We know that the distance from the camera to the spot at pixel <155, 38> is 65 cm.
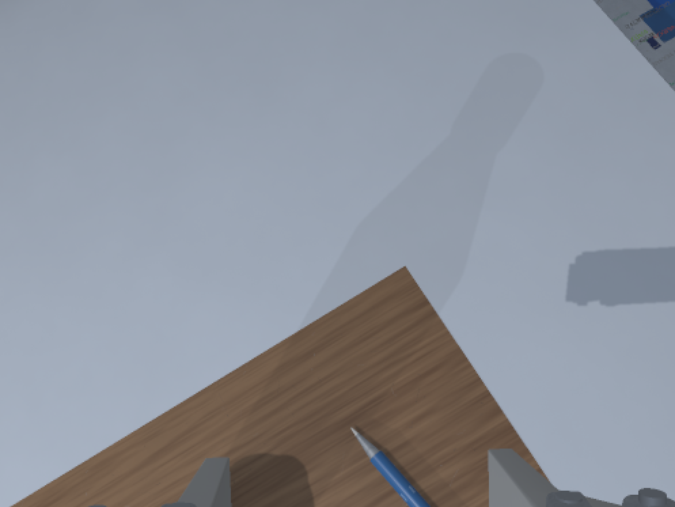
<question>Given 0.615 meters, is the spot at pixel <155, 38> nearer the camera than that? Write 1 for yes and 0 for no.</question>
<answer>0</answer>
